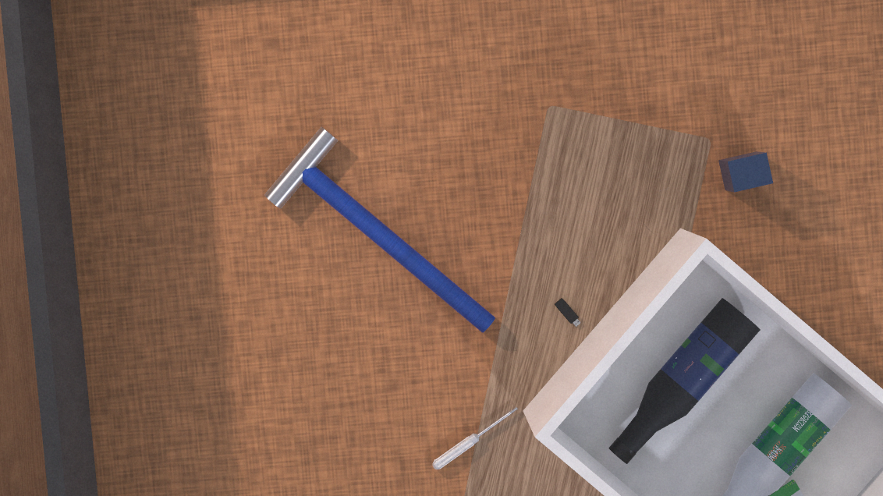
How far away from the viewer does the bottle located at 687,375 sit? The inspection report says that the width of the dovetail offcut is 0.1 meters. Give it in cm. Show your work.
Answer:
Physical size ≈ 6.0 cm
Edge pixels: (660, 368), (698, 401)
Size in the image = √((698 − 660)² + (401 − 368)²) = 50 px
Focal length ≈ 1670 px
Depth = focal length × physical size / size in the image = 1670 × 6.0 / 50 = 200.4 cm
